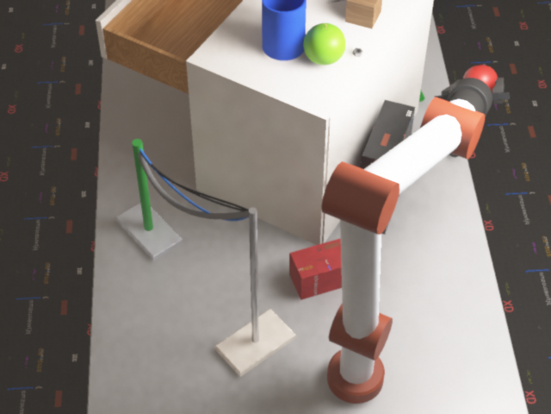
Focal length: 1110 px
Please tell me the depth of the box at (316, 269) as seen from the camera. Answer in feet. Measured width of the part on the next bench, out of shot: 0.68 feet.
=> Roughly 6.7 feet.
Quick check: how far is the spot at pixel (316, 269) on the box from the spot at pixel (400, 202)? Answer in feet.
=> Close to 1 foot.
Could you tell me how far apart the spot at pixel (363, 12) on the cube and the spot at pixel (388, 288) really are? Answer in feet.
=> Close to 1.7 feet.
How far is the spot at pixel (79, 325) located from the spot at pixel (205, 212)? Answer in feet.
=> Roughly 3.5 feet.
